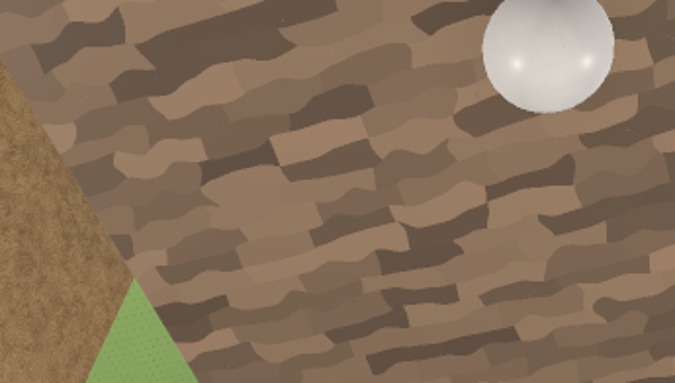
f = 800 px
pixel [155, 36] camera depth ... 15.2 inches.
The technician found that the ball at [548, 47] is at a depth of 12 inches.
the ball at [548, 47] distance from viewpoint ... 12 inches.
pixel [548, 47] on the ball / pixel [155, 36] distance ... 7 inches.
